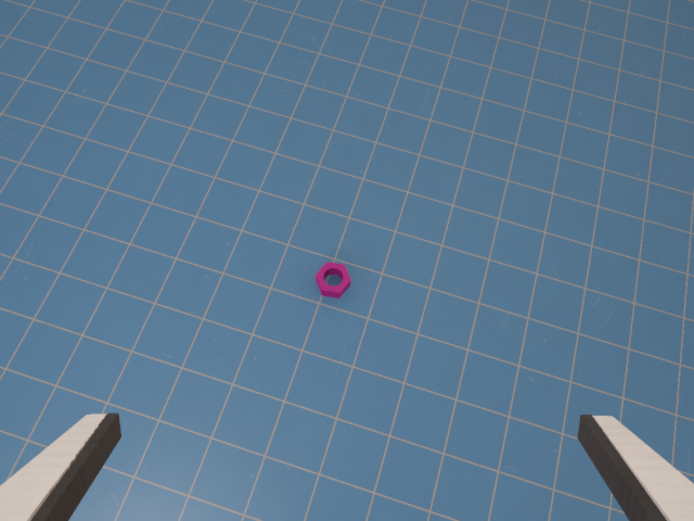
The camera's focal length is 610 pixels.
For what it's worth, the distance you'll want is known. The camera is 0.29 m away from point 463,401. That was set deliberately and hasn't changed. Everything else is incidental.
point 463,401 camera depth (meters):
0.29
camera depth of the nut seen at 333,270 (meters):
0.309
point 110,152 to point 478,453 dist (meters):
0.25
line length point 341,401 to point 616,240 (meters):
0.173
